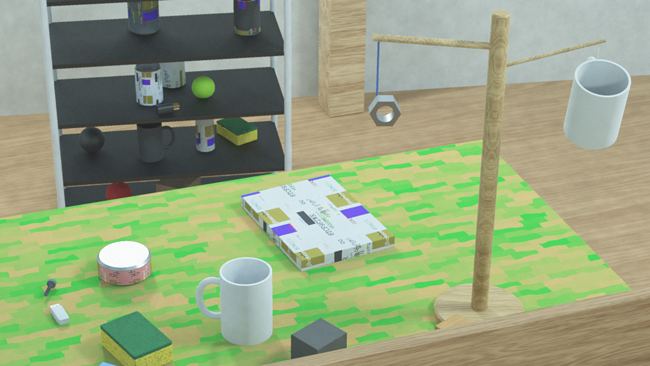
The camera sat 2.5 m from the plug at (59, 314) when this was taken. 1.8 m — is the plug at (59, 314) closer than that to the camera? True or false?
False.
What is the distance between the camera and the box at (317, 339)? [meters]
2.4 m.
